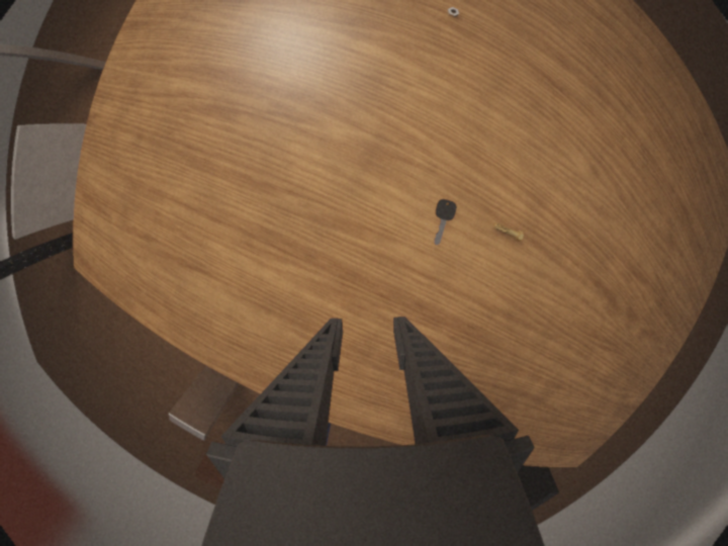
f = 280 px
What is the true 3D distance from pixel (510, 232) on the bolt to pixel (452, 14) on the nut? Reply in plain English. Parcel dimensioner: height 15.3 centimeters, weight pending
Around 30.1 centimeters, point to point.
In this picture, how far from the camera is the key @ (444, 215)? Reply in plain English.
It's roughly 32.5 centimeters from the lens.
